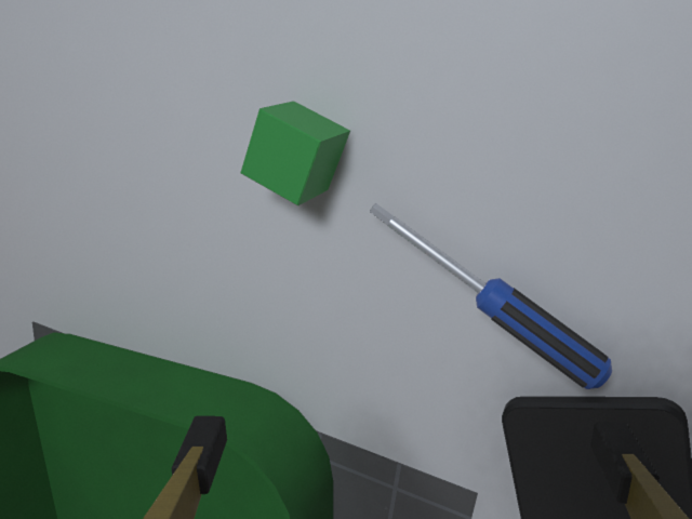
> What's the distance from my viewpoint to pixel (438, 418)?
0.292 meters
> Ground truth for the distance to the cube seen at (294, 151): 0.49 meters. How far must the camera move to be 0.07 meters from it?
0.42 meters
